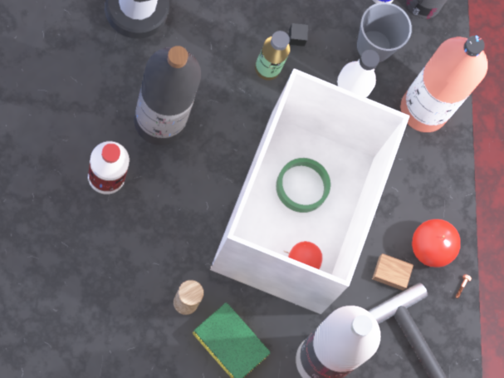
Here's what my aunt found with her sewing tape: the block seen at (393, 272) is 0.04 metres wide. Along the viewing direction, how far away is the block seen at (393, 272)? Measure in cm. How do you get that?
Actual span = 4.0 cm (as stated)
Endpoints: (376, 266), (408, 277)
Span in pixels = sqrt((408 - 376)^2 + (277 - 266)^2) = 34 px
Focal length: about 1470 px
Depth = focal length * actual span / span in pixels = 1470 * 4.0 / 34 = 172.9 cm
